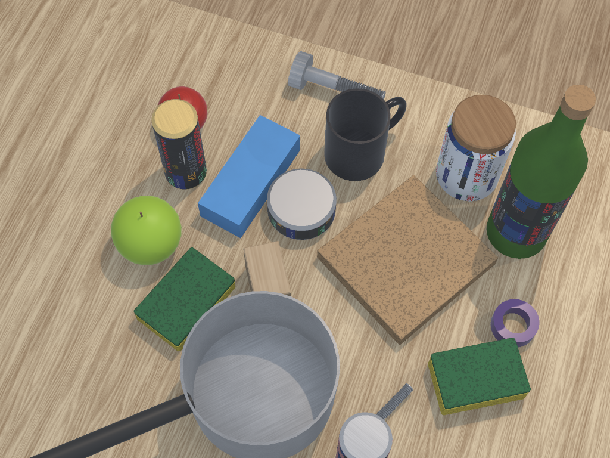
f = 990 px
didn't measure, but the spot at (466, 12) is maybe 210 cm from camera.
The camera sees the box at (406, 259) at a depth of 118 cm.
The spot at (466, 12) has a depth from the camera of 214 cm.
